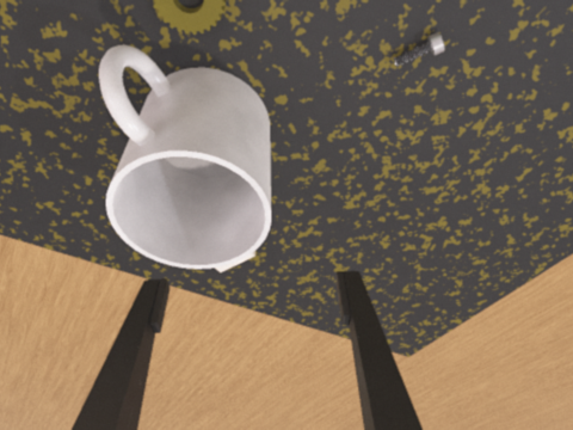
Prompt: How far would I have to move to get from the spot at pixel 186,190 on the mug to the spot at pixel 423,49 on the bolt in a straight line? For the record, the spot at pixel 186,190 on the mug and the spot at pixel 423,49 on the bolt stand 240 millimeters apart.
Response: 240 millimeters

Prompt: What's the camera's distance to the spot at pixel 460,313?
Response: approximately 620 millimeters

